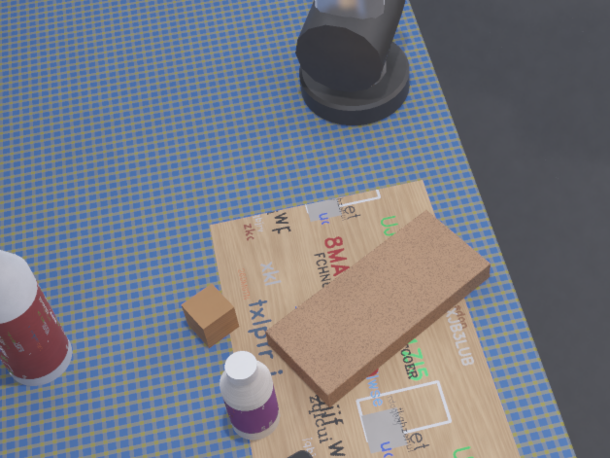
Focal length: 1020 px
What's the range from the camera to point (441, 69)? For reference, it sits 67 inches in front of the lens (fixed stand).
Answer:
67 inches
